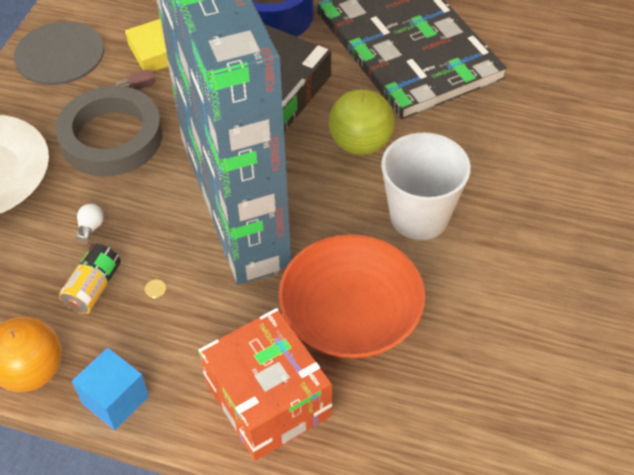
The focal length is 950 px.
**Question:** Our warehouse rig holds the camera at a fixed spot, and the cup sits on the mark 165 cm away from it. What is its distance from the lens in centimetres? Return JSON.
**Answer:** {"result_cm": 165}

